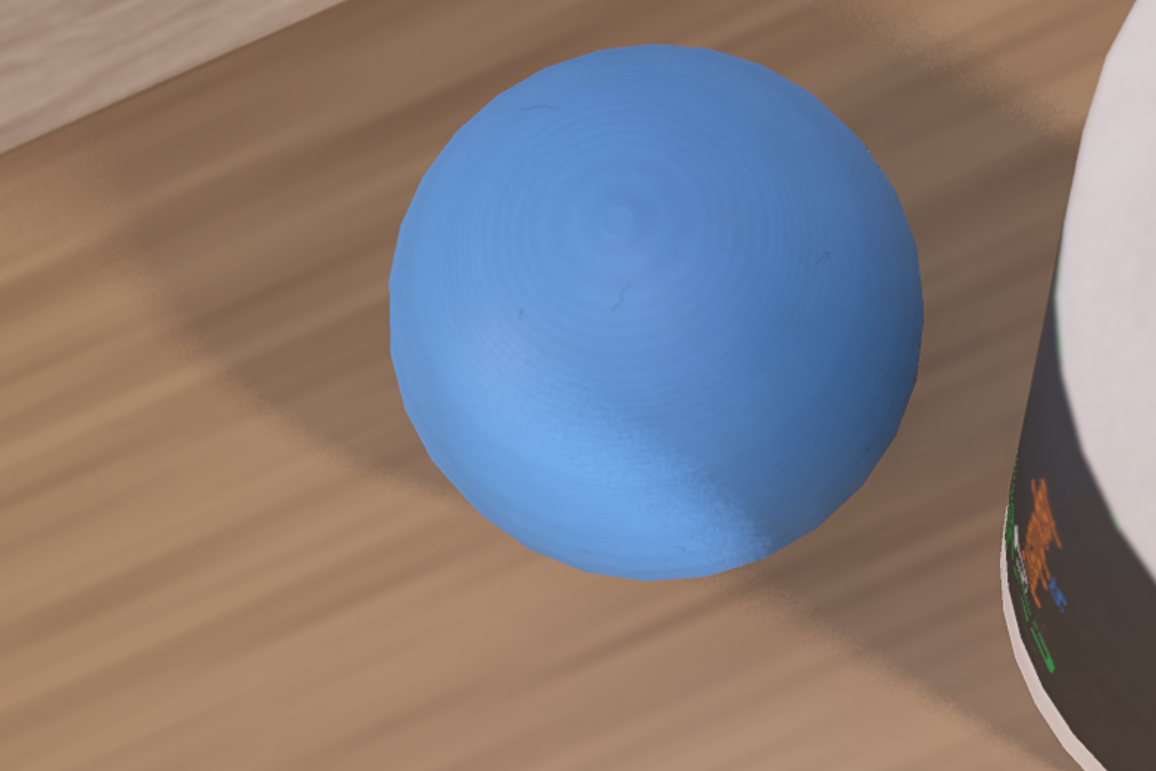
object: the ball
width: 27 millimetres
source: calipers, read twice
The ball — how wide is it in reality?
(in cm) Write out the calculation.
True size = 2.7 cm (your figure)
There's nothing to calculate: the width is 2.7 cm.
